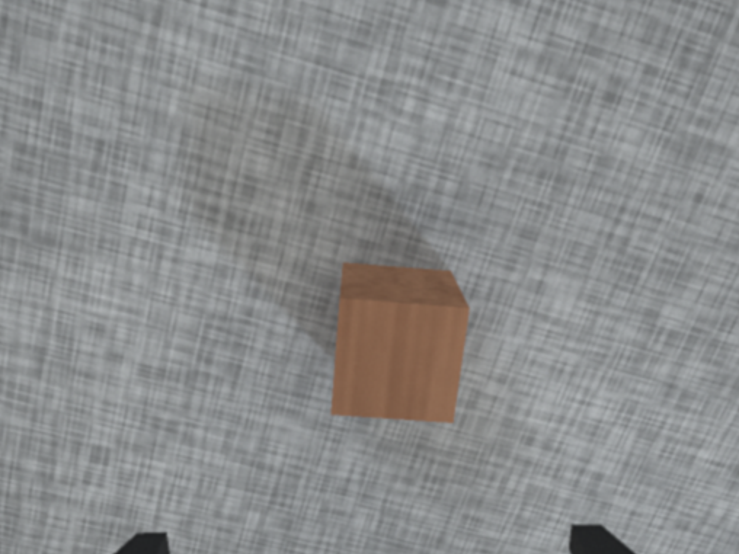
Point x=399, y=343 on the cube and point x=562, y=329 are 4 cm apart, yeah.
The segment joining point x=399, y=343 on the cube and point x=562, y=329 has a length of 4 cm.
